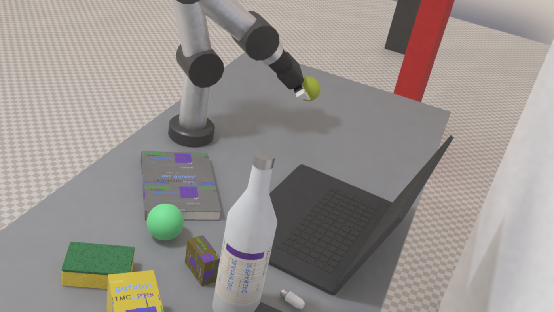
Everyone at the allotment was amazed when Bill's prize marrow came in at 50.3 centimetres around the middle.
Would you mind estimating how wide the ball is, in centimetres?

6.5 centimetres

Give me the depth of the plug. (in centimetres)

105.6 centimetres

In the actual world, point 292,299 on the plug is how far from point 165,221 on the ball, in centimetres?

26.2 centimetres

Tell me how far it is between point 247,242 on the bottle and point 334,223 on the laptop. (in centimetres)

37.9 centimetres

